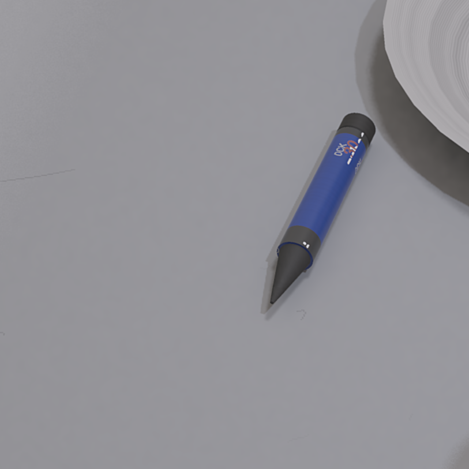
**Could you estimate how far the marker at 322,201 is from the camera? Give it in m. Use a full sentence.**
The depth at the marker at 322,201 is 0.588 m.

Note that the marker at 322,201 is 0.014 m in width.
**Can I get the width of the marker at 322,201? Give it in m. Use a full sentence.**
Width-wise, the marker at 322,201 comes in at 0.014 m.

